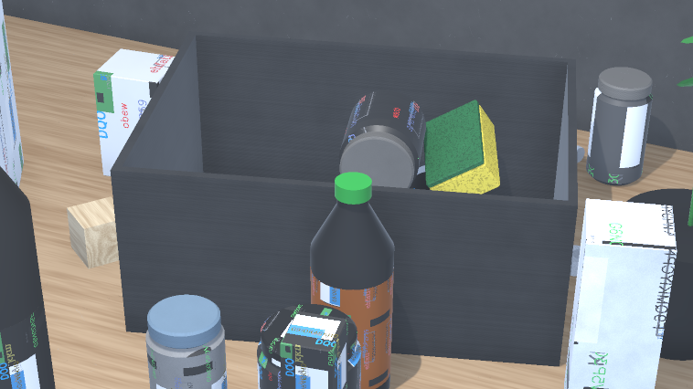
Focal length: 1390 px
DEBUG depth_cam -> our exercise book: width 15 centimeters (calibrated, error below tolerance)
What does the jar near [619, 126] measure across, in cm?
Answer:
6
